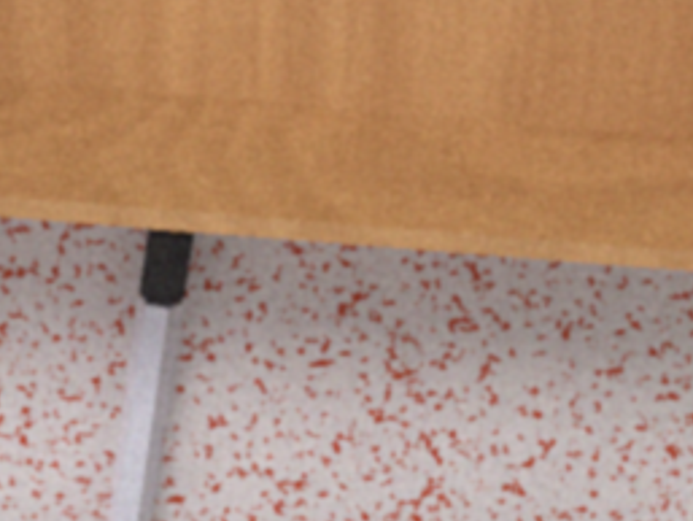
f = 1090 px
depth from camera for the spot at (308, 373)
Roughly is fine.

20 centimetres.

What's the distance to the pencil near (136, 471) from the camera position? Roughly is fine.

20 centimetres.

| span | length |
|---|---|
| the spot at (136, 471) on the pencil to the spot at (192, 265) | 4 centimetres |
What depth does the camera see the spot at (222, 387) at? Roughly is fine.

20 centimetres.

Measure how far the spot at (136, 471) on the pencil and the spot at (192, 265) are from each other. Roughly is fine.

4 centimetres.

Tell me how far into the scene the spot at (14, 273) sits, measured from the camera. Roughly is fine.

20 centimetres.

